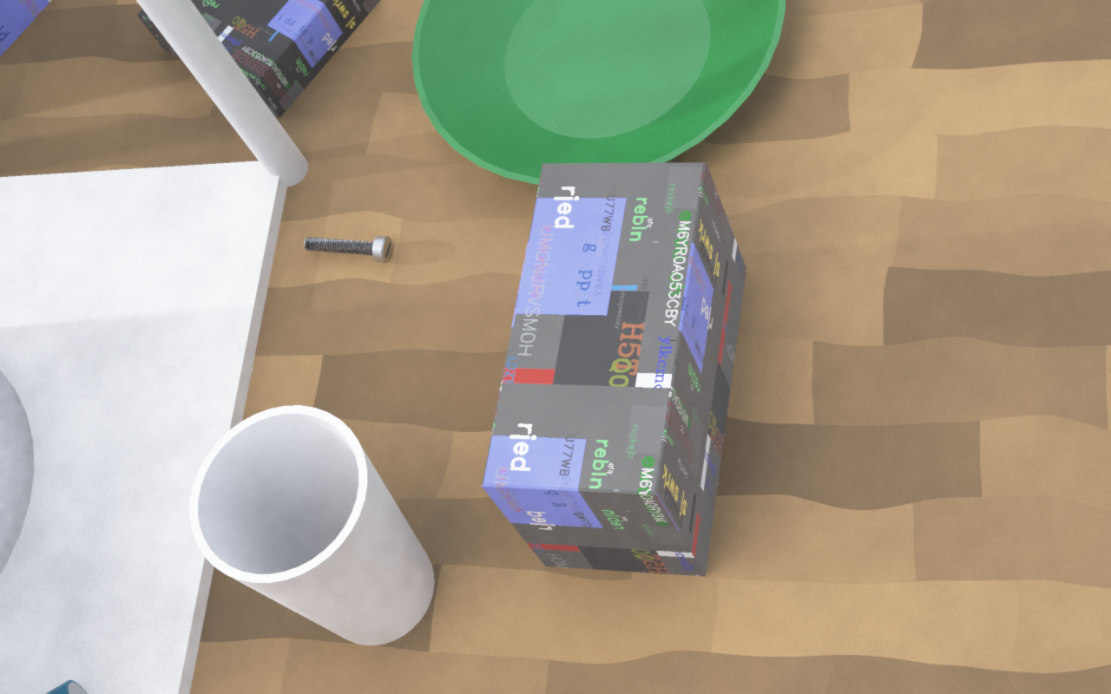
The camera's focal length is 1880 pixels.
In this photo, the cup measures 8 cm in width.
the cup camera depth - 93 cm.
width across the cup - 8 cm.
